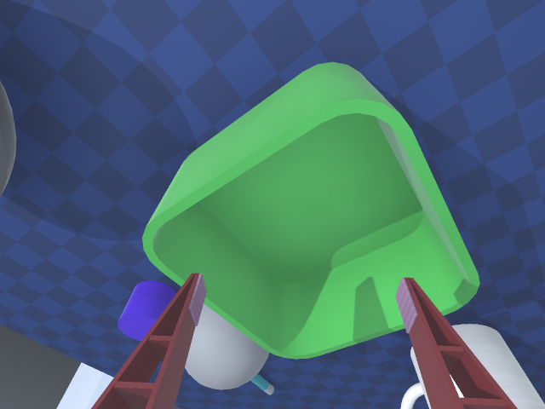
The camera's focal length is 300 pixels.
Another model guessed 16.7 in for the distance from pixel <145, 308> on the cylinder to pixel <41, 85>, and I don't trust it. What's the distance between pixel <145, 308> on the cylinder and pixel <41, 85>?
Just about 5.9 in.

